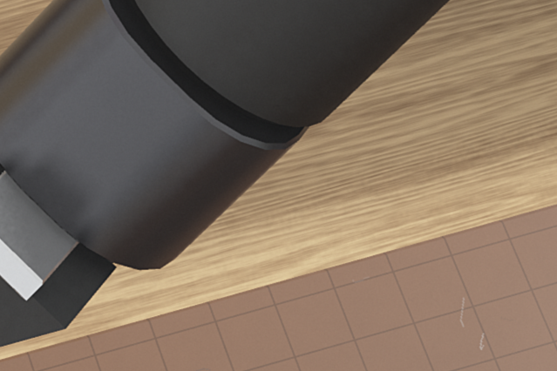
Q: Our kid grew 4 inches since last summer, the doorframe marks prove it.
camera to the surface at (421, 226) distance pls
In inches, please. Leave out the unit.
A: 65
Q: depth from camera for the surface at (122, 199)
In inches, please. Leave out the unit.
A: 24
